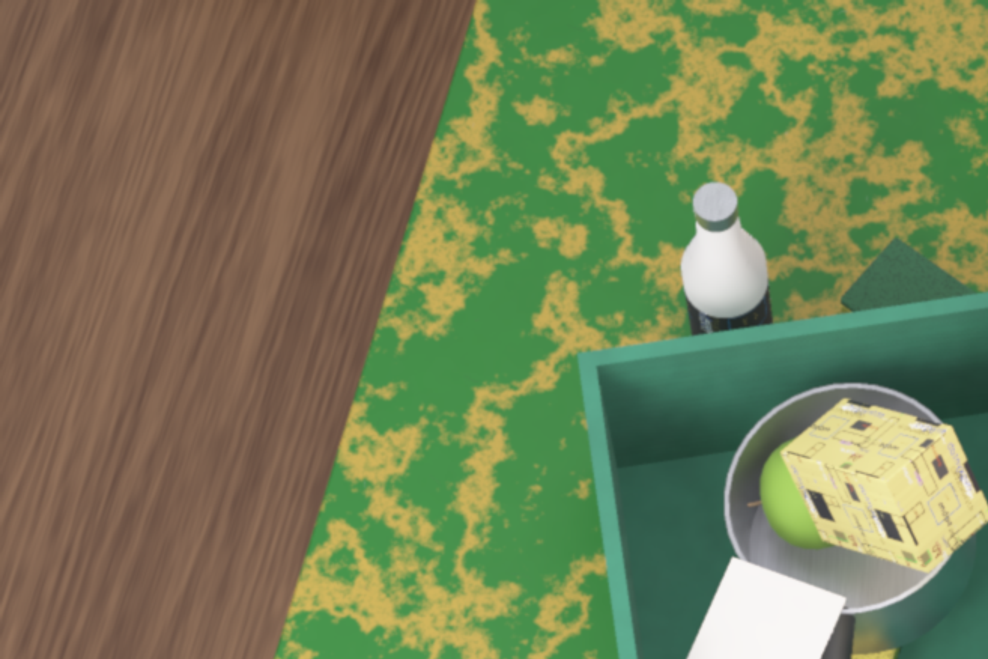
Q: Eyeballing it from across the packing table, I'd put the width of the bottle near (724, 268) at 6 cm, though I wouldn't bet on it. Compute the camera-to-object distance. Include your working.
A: True size ≈ 5.7 cm
Edge pixels: (681, 262), (762, 250)
Size in pixels = sqrt((762 - 681)^2 + (262 - 250)^2) = 82 px
Focal length ≈ 4260 px
Depth = focal length * true size / size in pixels = 4260 * 5.7 / 82 = 296.1 cm
